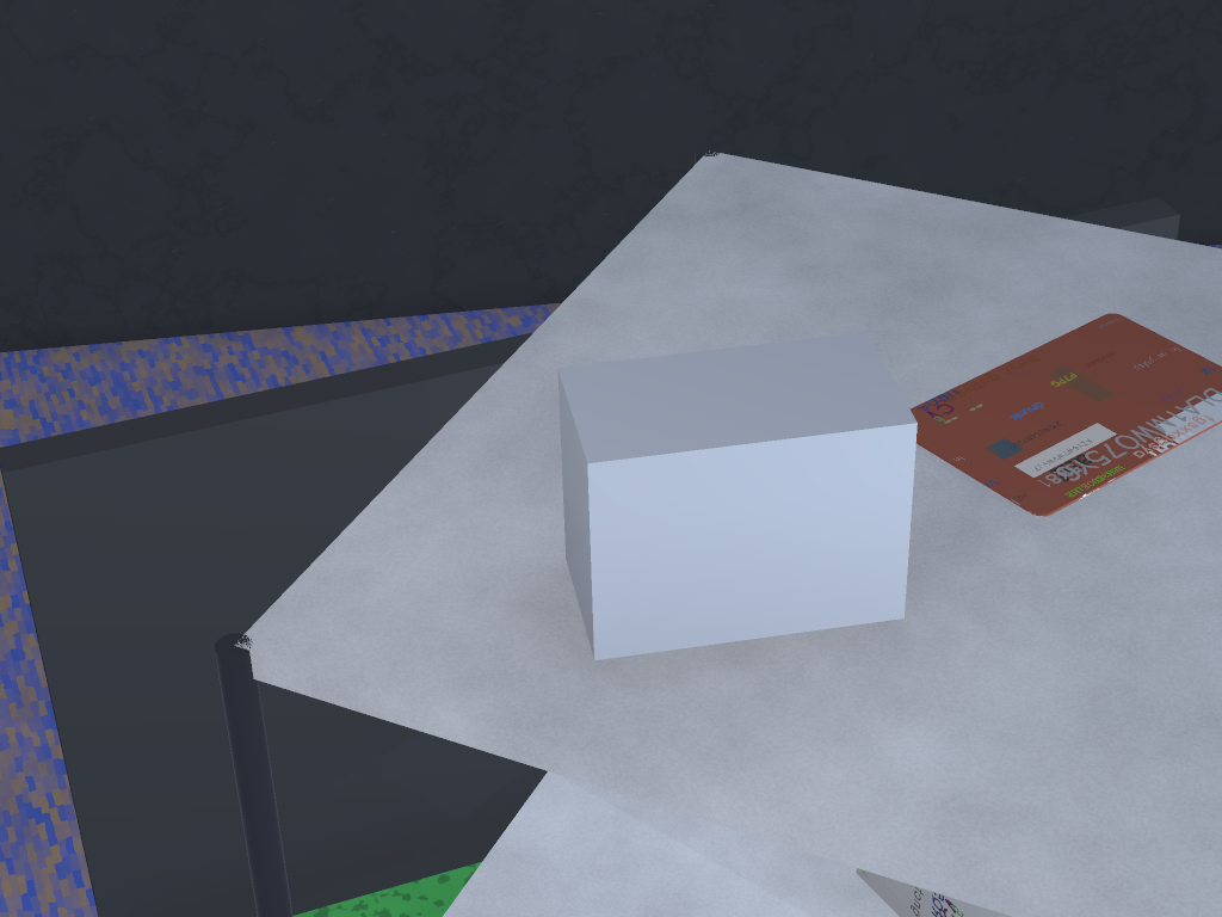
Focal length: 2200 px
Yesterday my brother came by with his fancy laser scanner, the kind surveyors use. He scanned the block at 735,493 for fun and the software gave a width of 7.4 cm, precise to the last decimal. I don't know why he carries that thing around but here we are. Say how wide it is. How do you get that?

Actual span = 7.4 cm (from the question)
Answer: 7.4 cm
